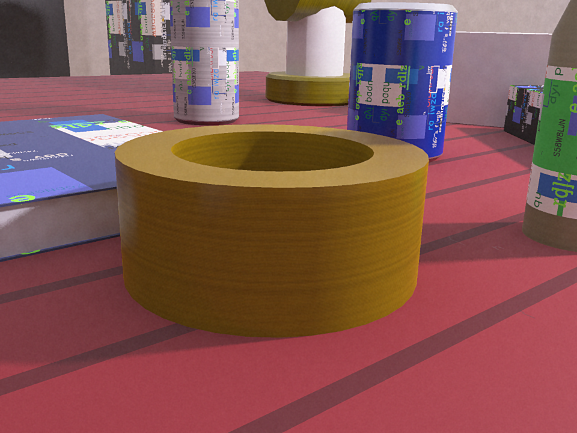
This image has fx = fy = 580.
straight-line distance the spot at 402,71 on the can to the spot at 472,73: 23.3 cm
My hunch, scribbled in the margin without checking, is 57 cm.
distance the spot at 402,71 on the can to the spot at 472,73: 23.3 cm
